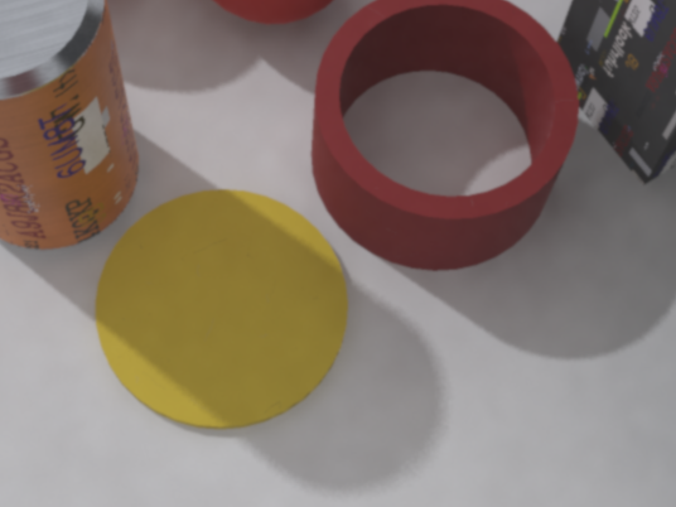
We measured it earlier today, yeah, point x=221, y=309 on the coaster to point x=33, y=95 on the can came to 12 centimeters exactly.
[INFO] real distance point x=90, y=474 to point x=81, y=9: 15.8 centimeters
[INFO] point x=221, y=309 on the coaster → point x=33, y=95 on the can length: 12 centimeters
